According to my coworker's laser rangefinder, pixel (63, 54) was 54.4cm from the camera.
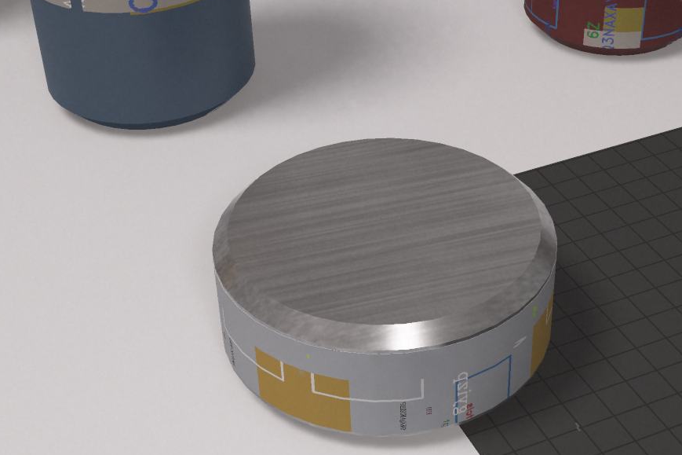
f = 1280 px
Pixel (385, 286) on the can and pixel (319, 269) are 2.2cm apart.
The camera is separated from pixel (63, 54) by 54.4cm.
